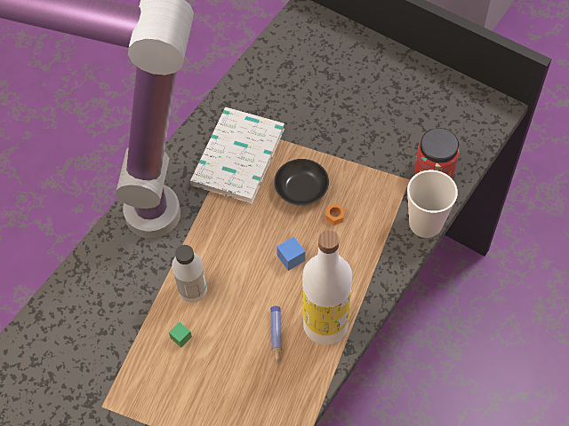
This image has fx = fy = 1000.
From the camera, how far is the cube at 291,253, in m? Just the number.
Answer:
1.74
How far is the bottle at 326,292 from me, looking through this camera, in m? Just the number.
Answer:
1.52
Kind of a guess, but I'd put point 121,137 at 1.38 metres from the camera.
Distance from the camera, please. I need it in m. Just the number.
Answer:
2.66
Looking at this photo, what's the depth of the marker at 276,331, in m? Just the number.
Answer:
1.68
